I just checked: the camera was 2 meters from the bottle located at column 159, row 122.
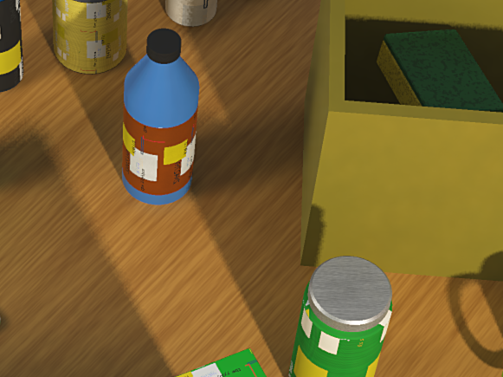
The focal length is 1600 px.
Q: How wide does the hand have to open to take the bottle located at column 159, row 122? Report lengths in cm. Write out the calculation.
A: Distance from the camera = 200.0 cm (from the question)
Opposite edges: (123, 115), (196, 117)
Size in the image = sqrt((196 - 123)^2 + (117 - 115)^2) = 73 px
True size = distance from the camera * size in the image / focal length = 200.0 * 73 / 1600 = 9.1 cm
